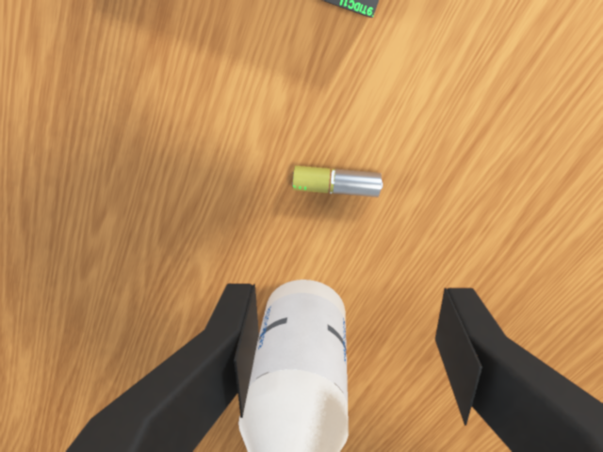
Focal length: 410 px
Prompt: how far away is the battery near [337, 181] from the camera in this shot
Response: Approximately 23.2cm.

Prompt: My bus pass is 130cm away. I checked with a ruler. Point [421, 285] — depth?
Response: 27.6cm or so.

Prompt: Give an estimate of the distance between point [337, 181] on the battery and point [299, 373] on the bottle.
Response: Estimated: 10.5cm.

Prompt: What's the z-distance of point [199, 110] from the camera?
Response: That's 23.3cm.

